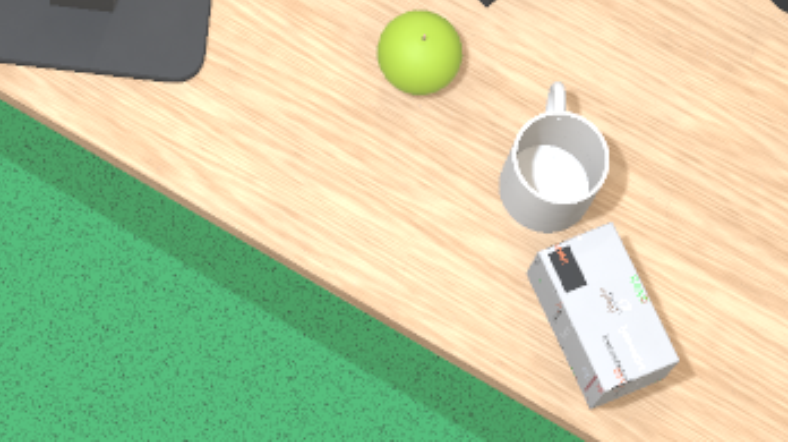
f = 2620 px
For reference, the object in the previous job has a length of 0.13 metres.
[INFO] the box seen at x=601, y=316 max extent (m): 0.13
